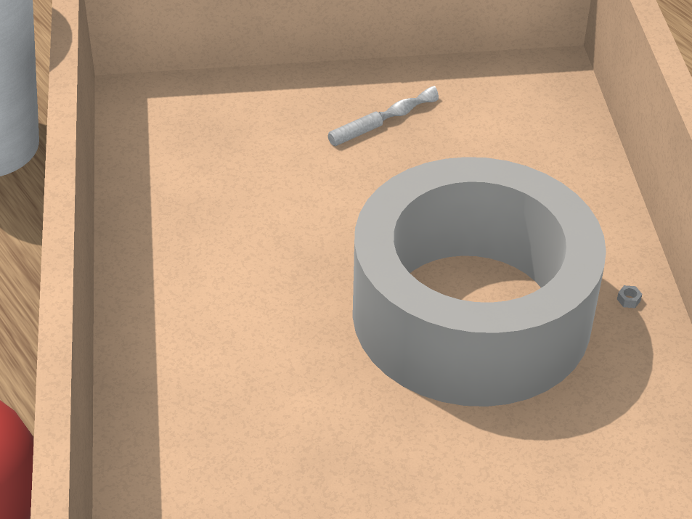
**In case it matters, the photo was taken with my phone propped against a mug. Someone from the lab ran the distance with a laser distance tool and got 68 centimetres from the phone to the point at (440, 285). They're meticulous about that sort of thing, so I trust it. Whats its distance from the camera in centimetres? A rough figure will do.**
That's given as 68 centimetres.

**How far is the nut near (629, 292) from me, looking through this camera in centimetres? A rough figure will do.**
68 centimetres from the camera.

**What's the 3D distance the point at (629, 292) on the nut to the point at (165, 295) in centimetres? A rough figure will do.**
Straight line: 22 centimetres.

